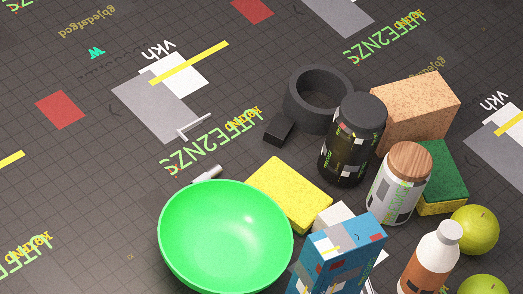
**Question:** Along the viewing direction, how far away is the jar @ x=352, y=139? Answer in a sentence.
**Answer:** Relative to the camera, the jar @ x=352, y=139 sits at a depth of 1.39 m.

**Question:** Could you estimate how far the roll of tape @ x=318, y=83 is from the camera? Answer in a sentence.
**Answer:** The camera sees the roll of tape @ x=318, y=83 at a depth of 1.57 m.

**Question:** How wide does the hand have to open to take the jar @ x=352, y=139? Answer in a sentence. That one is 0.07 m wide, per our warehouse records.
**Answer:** The width across the jar @ x=352, y=139 works out to 0.07 m.

